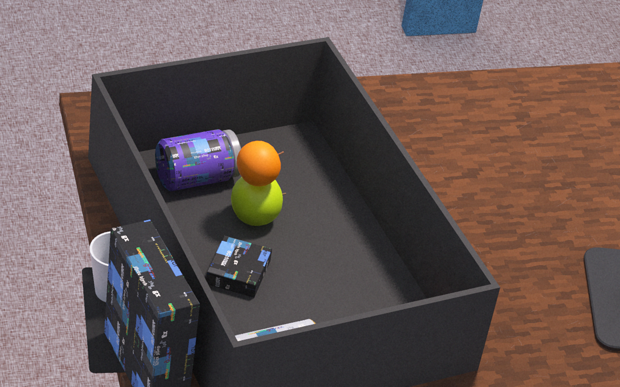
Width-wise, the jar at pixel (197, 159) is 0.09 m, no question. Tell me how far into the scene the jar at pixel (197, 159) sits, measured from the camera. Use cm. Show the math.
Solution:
Actual size ≈ 9.0 cm (as stated)
Opposite edges: (194, 133), (203, 184)
Size in pixels = √((203 − 194)² + (184 − 133)²) = 52 px
Focal length ≈ 1740 px
Depth = focal length × actual size ÷ size in pixels = 1740 × 9.0 ÷ 52 = 301.2 cm
